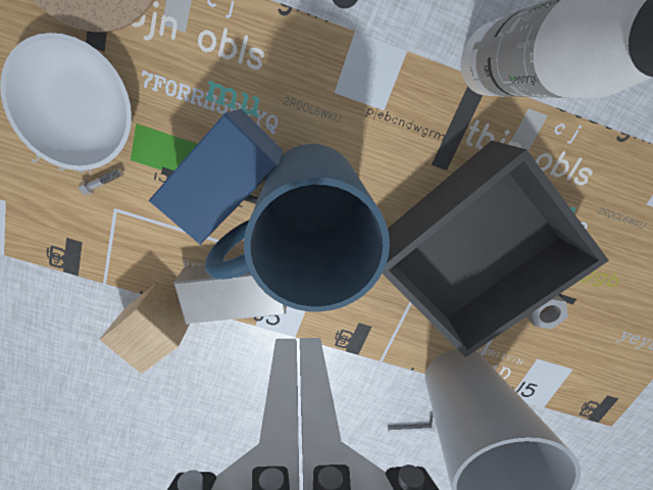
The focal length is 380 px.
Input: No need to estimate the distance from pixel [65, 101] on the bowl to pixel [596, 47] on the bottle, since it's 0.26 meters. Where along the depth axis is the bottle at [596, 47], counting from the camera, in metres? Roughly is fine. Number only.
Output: 0.13
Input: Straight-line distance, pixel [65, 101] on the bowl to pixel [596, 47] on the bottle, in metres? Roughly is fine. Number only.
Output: 0.26
